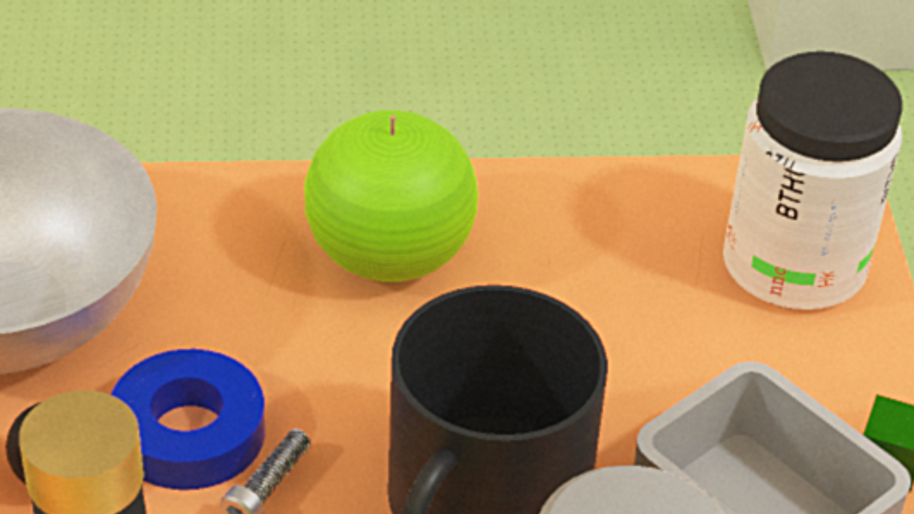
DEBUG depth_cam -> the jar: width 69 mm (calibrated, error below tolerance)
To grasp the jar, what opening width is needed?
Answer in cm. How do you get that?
Real span = 6.9 cm (given)
Answer: 6.9 cm
